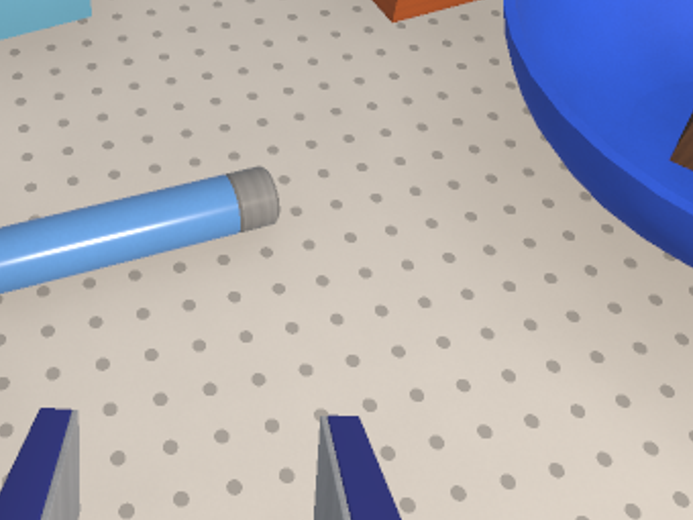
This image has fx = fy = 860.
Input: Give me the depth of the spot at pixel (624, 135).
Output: 10.1 inches or so.
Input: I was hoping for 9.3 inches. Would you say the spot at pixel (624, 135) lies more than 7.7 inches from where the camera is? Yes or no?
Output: yes
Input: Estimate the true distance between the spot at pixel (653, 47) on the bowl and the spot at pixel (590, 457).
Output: 5.4 inches
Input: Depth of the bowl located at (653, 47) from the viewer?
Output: I'd estimate 10.9 inches.
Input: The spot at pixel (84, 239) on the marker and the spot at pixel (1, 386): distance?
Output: Roughly 1.5 inches.
